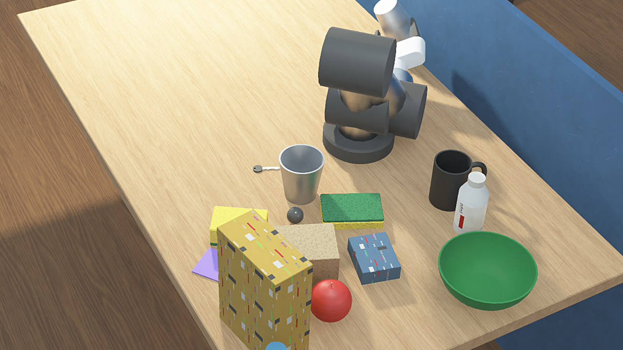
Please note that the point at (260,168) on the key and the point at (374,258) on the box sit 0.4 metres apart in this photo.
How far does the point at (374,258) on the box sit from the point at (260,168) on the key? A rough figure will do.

0.4 metres

